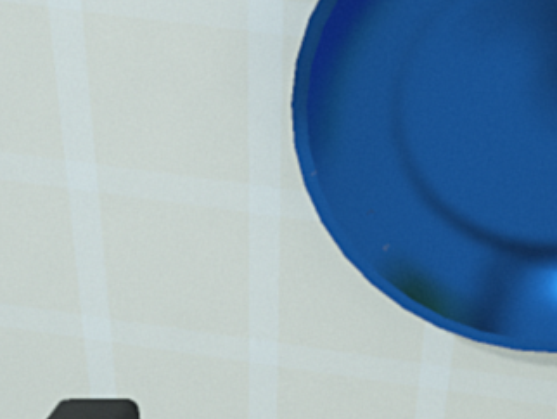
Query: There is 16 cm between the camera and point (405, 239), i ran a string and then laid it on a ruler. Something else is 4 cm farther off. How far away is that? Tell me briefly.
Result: It works out to 20 cm.
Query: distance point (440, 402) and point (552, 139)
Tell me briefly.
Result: In the real scene, point (440, 402) and point (552, 139) are separated by 6.4 cm, point to point.
